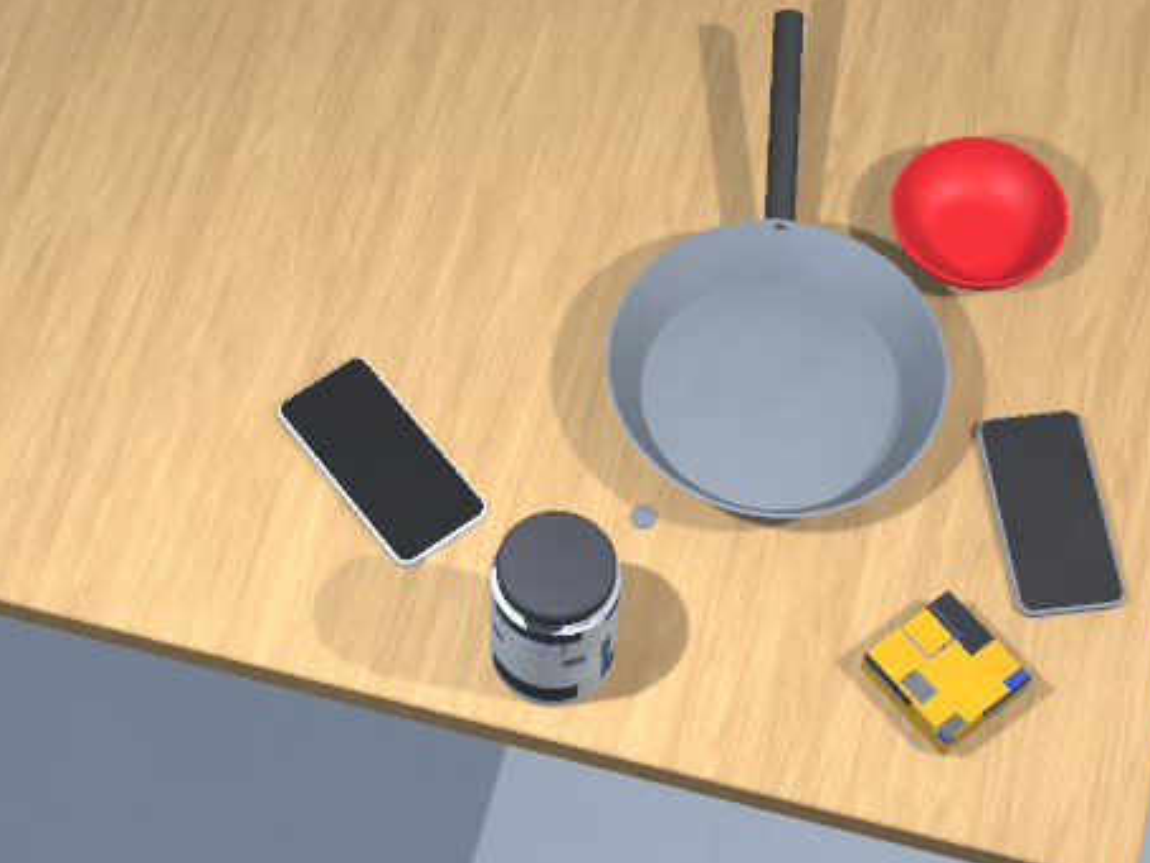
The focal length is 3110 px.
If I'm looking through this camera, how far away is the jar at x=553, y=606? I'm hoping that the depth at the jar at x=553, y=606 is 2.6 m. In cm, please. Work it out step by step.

Actual size ≈ 8.0 cm
Edge pixels: (493, 604), (617, 610)
Apparent size = √((617 − 493)² + (610 − 604)²) = 124 px
Depth = focal length × actual size / apparent size = 3110 × 8.0 / 124 = 200.6 cm
